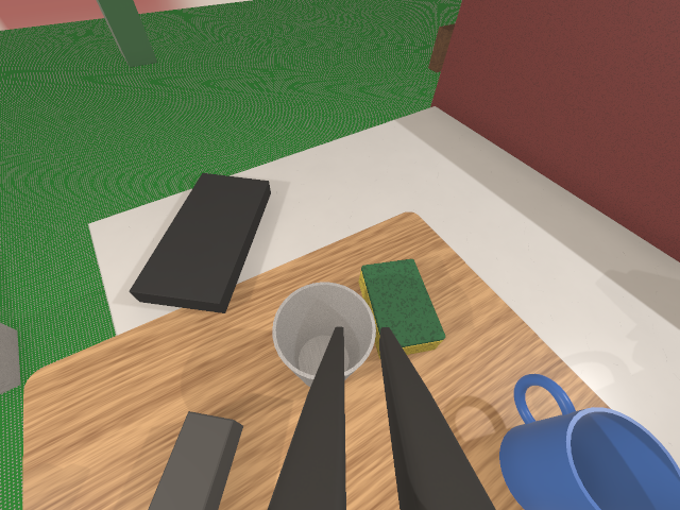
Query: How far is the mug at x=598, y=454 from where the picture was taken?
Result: 262 mm
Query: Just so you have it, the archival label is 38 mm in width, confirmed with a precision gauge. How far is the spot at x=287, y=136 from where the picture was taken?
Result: 2045 mm
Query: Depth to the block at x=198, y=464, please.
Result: 238 mm
